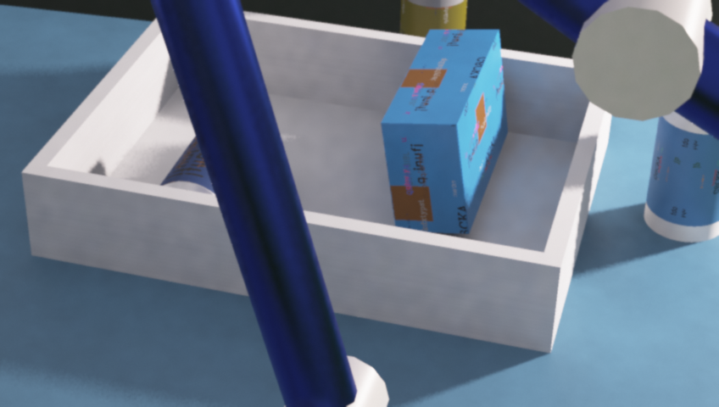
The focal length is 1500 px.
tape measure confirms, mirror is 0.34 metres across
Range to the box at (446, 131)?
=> 1.12 metres
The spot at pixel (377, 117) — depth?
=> 1.33 metres
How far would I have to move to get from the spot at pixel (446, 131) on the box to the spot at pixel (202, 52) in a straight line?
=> 0.44 metres
